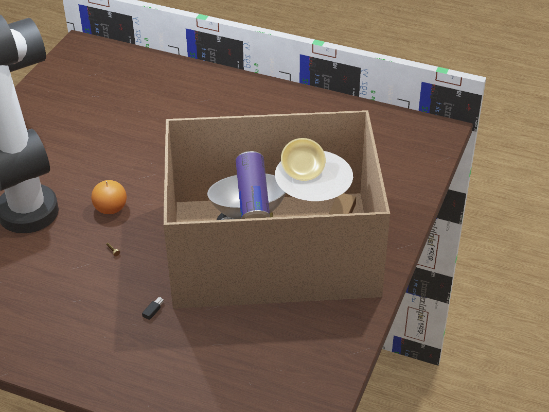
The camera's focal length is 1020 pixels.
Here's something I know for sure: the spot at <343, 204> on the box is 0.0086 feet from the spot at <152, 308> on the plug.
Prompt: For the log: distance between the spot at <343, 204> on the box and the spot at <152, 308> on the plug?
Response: That 0.0086 feet doesn't fit this picture. I'd estimate 1.4 feet.

